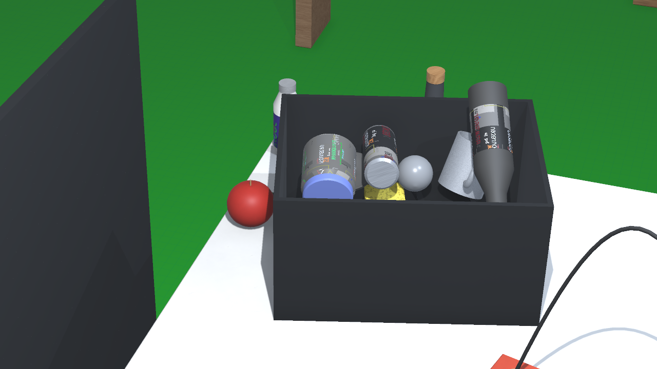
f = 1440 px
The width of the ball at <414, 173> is 5cm.
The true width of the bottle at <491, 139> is 6cm.
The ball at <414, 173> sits 222cm from the camera.
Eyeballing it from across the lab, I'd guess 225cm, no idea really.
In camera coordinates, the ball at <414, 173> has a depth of 222cm.
